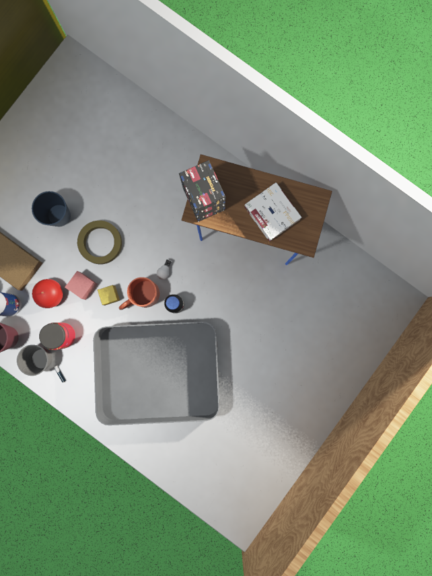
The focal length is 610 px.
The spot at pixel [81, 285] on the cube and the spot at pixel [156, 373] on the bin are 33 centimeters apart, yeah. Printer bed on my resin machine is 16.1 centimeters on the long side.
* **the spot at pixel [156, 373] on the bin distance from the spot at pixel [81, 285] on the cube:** 33 centimeters
